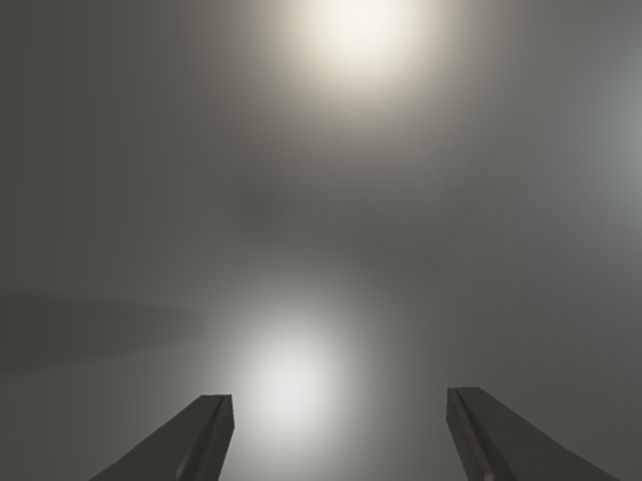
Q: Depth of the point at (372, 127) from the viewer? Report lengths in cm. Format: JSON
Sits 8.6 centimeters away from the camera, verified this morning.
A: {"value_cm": 8.6}
